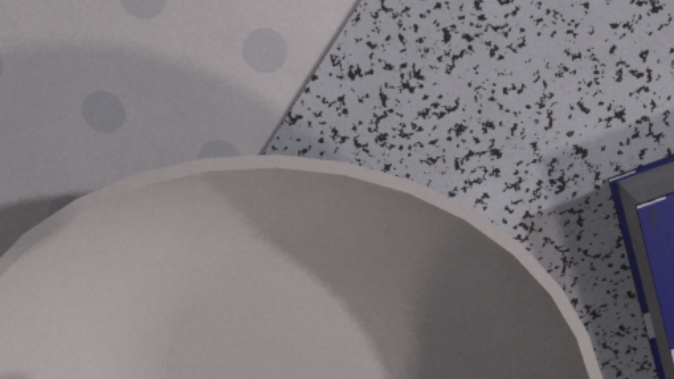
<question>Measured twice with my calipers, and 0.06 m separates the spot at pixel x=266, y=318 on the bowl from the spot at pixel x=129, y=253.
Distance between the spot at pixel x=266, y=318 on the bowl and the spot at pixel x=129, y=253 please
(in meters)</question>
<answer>No need to estimate: it's 0.06 m.</answer>
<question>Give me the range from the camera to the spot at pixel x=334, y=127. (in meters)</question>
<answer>That's 0.24 m.</answer>
